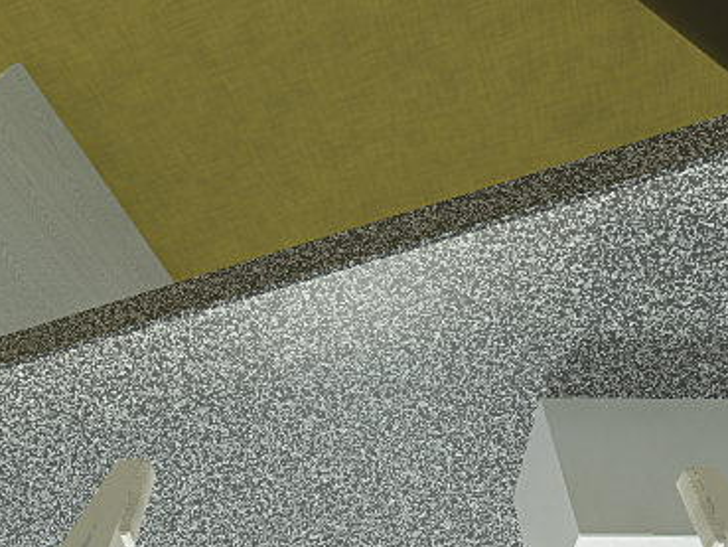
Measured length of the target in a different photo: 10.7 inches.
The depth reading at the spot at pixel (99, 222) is 44.1 inches.
